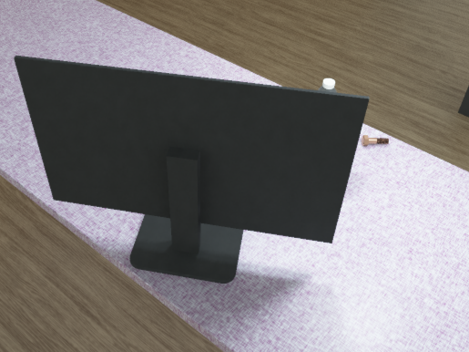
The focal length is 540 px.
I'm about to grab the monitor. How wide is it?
around 57.3cm
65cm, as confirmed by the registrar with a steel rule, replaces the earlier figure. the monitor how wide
65cm
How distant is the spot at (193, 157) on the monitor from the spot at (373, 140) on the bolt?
around 69.4cm
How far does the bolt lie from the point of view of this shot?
around 154cm
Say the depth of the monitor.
around 106.5cm
